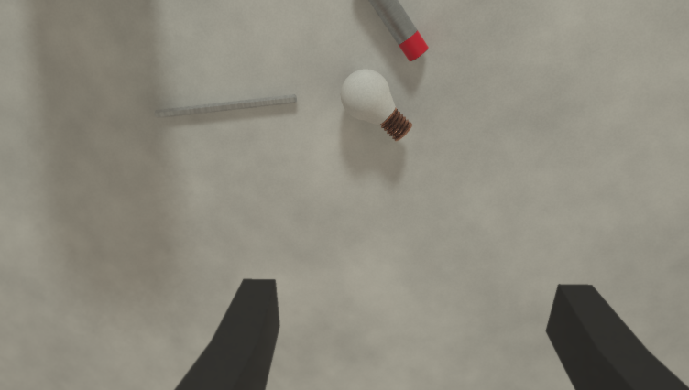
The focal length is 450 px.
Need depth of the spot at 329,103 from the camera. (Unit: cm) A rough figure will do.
23 cm.
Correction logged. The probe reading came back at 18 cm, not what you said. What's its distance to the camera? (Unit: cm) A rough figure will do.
18 cm.
